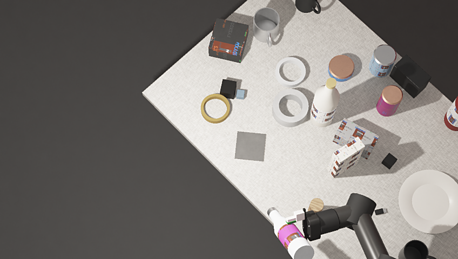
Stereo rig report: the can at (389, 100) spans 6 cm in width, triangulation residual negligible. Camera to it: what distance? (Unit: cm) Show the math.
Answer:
Real span = 6.0 cm (as stated)
Endpoints: (380, 96), (398, 105)
Apparent span = sqrt((398 - 380)^2 + (105 - 96)^2) = 20 px
Focal length: about 900 px
Distance = focal length * real span / apparent span = 900 * 6.0 / 20 = 270.0 cm
